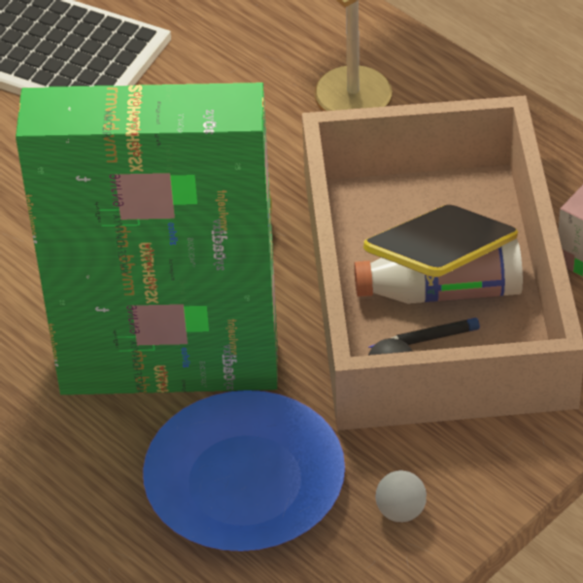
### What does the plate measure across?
approx. 0.16 metres

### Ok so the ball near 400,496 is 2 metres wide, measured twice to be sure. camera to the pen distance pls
approx. 1.79 metres

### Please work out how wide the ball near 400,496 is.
Roughly 0.04 metres. The 2 metres figure must have the wrong number or unit.

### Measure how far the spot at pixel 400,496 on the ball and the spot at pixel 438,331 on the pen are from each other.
approx. 0.19 metres

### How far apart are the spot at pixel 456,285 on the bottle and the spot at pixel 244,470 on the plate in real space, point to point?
approx. 0.25 metres

